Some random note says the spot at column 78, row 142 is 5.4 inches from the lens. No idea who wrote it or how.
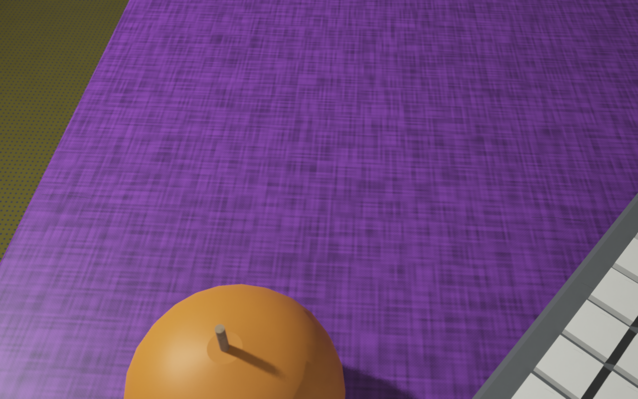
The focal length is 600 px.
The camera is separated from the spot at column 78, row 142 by 11.4 inches.
